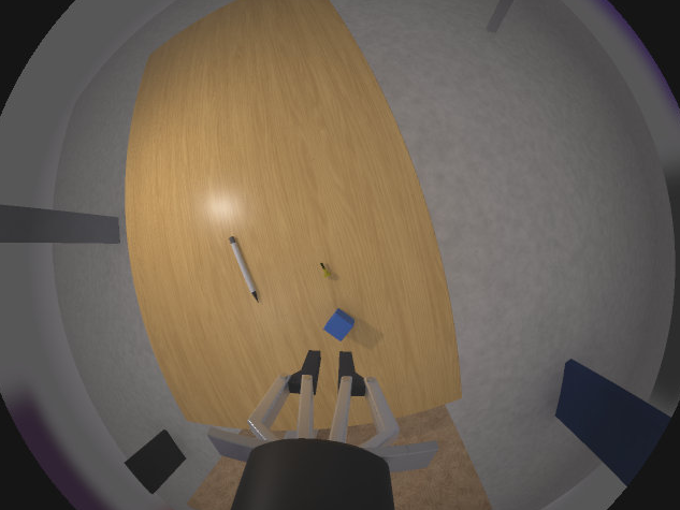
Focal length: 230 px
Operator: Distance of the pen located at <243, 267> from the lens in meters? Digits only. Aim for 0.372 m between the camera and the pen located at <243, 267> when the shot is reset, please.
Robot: 0.37
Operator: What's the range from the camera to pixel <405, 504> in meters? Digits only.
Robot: 0.251
